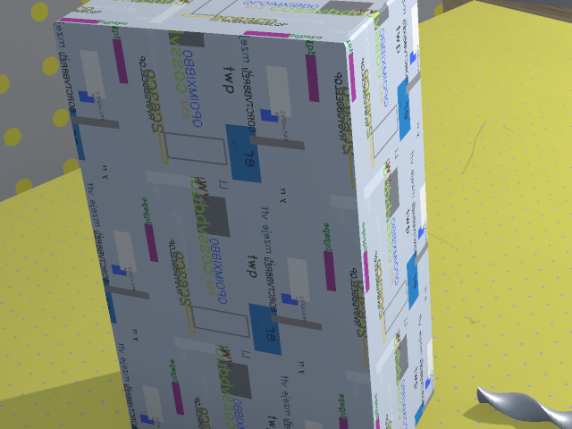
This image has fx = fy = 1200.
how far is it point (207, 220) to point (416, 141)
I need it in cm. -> 7.4 centimetres.
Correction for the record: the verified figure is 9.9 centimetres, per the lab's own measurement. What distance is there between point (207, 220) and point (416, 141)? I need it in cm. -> 9.9 centimetres.
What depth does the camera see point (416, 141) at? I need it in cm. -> 52.9 centimetres.
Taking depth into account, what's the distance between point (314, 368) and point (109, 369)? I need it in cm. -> 16.7 centimetres.
